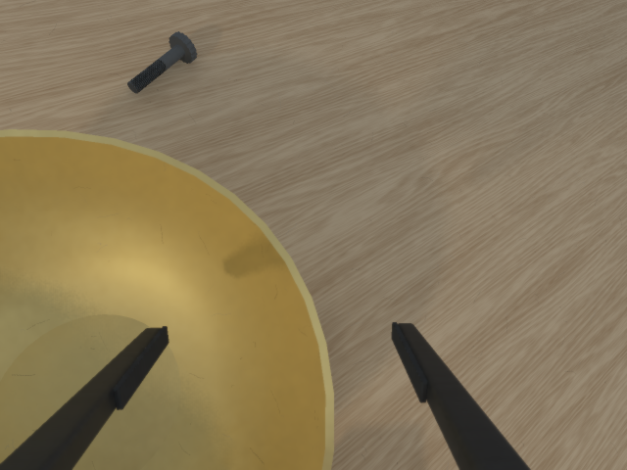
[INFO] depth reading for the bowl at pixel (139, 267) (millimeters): 172
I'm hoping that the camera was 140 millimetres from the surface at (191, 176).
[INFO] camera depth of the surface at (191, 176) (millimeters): 133
